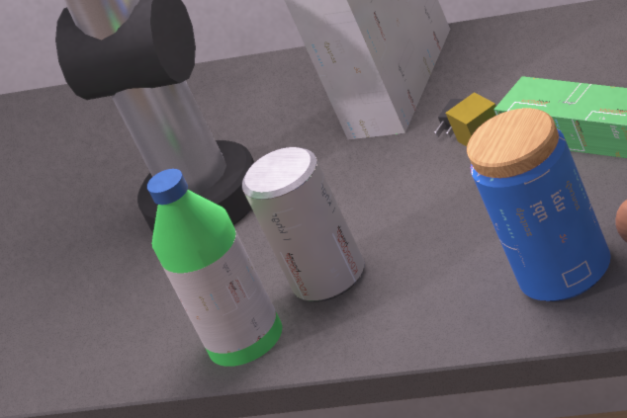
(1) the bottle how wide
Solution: 6 cm
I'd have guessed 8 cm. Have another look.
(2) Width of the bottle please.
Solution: 6 cm
